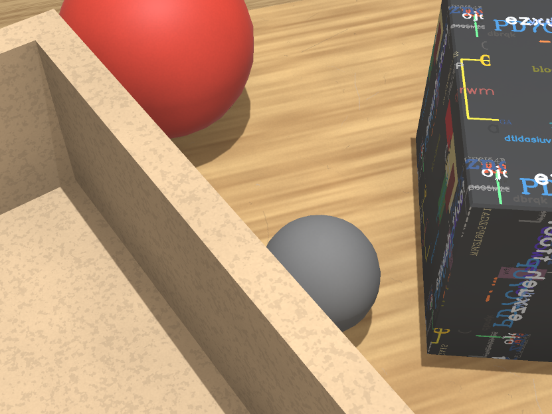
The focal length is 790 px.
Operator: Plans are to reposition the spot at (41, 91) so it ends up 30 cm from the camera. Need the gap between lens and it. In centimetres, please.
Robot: 29.4
